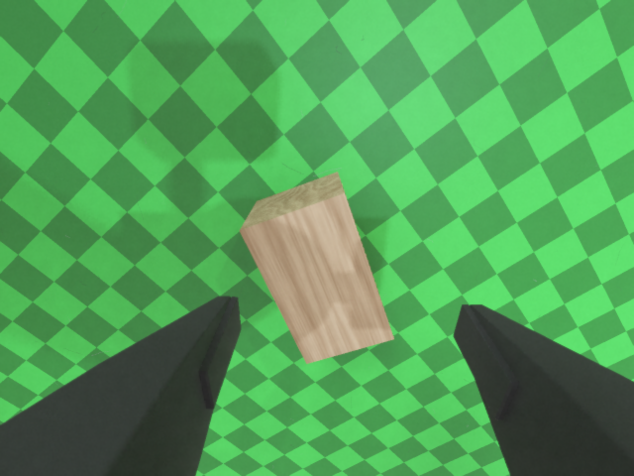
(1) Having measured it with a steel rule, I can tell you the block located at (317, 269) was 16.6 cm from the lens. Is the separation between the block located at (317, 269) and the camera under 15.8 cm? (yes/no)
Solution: no
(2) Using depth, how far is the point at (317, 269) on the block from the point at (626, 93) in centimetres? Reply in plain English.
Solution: Between the point at (317, 269) on the block and the point at (626, 93), the distance is 20.3 cm.
